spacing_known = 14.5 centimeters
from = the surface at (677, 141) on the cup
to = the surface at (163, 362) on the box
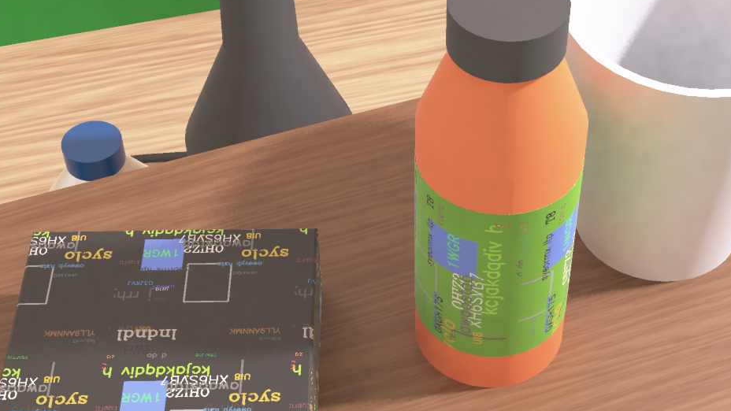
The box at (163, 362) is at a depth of 36.6 centimeters.
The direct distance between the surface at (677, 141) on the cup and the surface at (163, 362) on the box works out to 14.5 centimeters.
